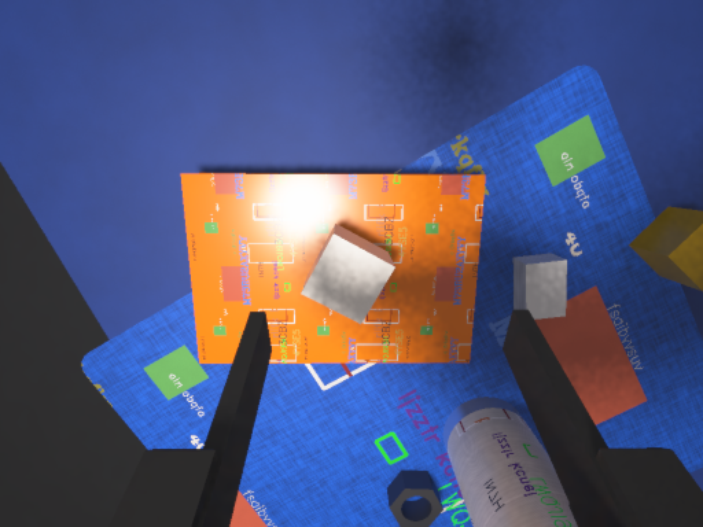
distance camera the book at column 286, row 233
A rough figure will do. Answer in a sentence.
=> The depth of the book at column 286, row 233 is 0.25 m.
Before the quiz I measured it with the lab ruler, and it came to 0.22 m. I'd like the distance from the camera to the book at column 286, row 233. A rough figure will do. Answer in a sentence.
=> The book at column 286, row 233 has a depth from the camera of 0.22 m.
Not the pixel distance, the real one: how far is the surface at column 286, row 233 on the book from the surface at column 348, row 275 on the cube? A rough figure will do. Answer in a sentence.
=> A string stretched from the surface at column 286, row 233 on the book to the surface at column 348, row 275 on the cube would measure 0.05 m.
